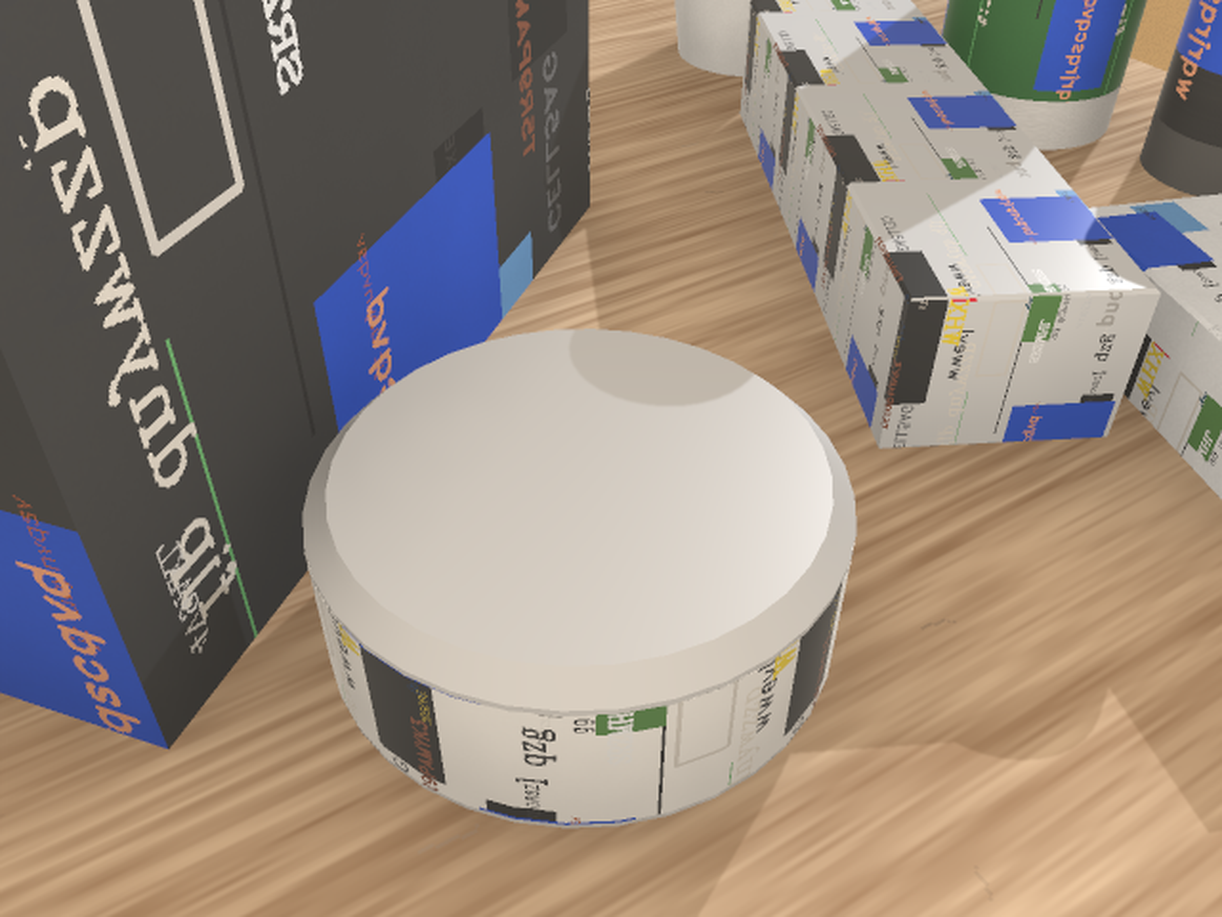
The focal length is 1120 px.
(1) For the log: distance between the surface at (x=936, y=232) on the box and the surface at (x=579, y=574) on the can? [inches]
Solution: 4.6
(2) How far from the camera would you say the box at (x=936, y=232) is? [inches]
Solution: 8.9
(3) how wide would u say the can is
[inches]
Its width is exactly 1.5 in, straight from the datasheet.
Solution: 1.5
